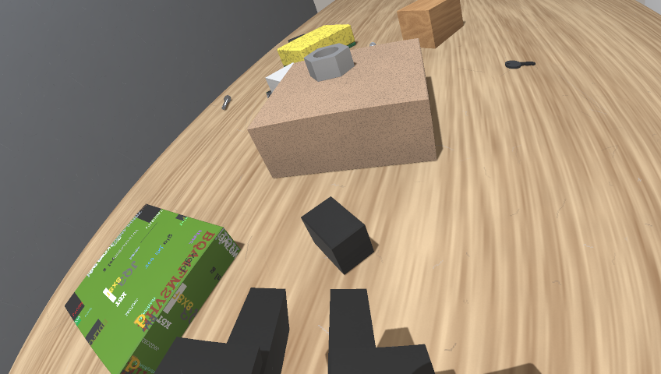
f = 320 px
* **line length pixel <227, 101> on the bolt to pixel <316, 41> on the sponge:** 7 inches
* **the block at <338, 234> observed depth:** 7 inches
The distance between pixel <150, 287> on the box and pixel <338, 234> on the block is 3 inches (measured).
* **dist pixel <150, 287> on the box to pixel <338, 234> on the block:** 3 inches
